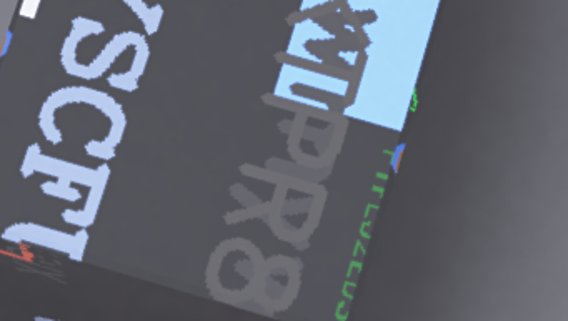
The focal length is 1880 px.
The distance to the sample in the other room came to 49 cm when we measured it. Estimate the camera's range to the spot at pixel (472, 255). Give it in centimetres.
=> 29.1
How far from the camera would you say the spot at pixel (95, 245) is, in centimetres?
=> 19.1
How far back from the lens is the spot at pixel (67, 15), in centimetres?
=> 19.8
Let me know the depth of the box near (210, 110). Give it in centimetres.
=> 19.5
